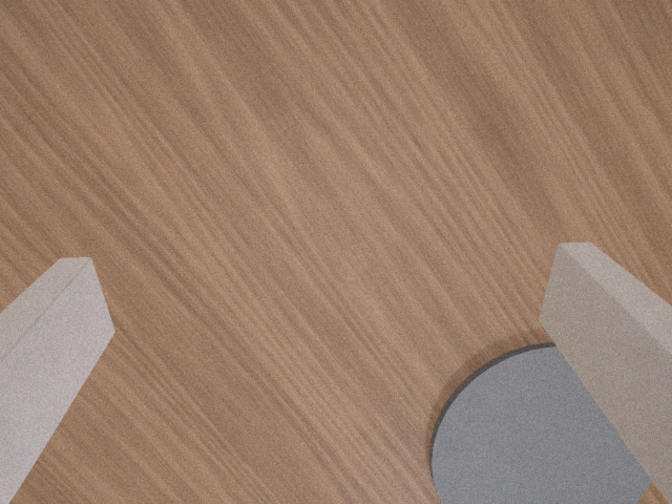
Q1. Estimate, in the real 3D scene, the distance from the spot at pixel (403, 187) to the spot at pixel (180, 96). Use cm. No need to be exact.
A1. 8 centimeters

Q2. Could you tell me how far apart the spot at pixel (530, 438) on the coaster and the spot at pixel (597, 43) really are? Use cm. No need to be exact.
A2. 15 centimeters

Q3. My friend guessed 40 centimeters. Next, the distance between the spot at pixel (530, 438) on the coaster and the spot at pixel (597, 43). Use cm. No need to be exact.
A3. 15 centimeters

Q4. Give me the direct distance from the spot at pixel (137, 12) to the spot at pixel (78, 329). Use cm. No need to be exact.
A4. 11 centimeters

